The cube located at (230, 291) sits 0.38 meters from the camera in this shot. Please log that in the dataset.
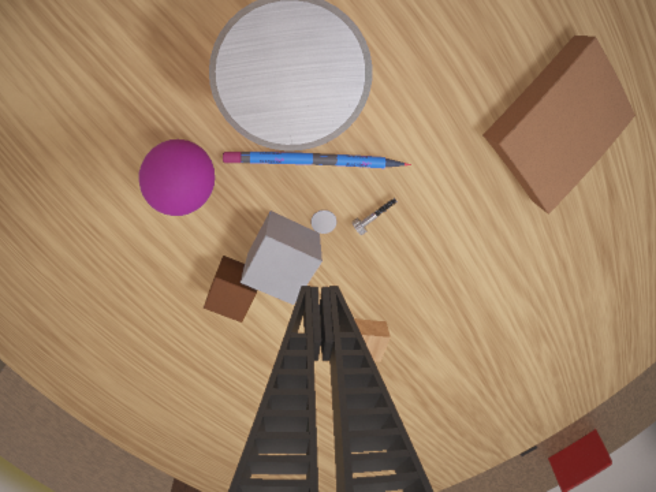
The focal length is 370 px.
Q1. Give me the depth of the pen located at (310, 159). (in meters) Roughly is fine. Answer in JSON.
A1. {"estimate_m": 0.35}

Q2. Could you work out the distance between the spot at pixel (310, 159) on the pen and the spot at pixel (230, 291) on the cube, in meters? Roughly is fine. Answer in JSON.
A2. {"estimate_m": 0.16}

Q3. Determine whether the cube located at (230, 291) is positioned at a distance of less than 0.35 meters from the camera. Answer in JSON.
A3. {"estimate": false}

